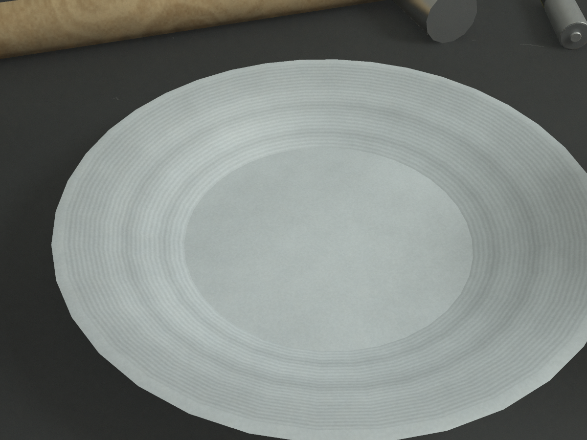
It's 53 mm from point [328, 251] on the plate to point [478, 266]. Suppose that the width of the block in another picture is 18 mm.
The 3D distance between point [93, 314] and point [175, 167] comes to 86 mm.
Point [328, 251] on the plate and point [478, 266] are 53 mm apart.
